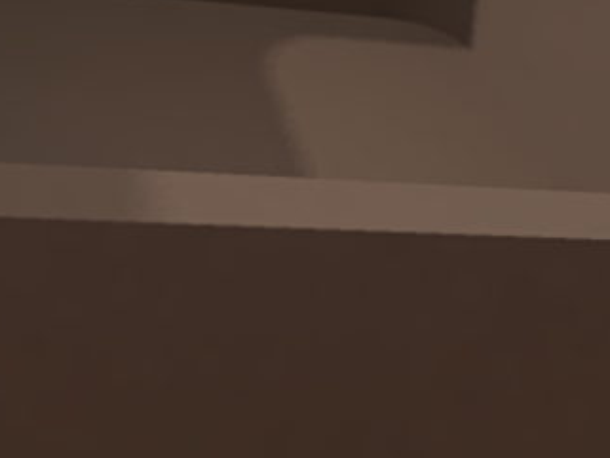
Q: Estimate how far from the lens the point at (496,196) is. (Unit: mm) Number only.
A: 141
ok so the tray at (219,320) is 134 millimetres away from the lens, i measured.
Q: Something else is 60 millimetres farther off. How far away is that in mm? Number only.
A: 194
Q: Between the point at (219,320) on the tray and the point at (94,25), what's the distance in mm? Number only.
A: 114
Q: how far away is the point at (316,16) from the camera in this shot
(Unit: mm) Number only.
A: 258
